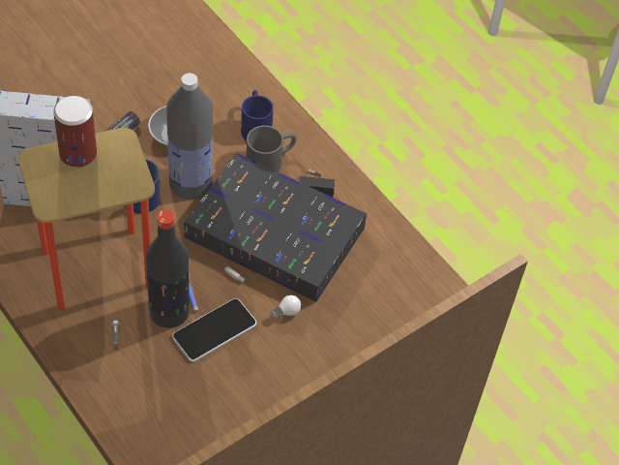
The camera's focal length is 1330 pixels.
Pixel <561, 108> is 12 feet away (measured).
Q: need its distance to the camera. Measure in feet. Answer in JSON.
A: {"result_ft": 12}
